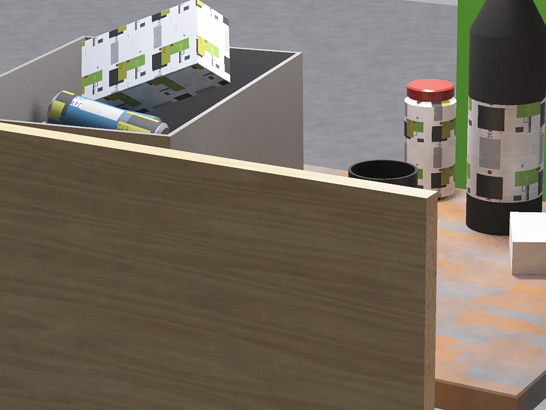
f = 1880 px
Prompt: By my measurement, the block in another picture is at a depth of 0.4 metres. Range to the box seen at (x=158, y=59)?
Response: Along the camera's viewing axis, the box seen at (x=158, y=59) is 2.2 metres out.

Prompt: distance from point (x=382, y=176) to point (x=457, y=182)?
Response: Between point (x=382, y=176) and point (x=457, y=182), the distance is 1.5 metres.

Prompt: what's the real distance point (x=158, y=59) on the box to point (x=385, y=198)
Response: The Euclidean distance from point (x=158, y=59) on the box to point (x=385, y=198) measures 0.7 metres.

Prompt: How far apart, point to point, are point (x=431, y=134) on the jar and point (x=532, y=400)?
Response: The 3D distance between point (x=431, y=134) on the jar and point (x=532, y=400) comes to 0.6 metres.

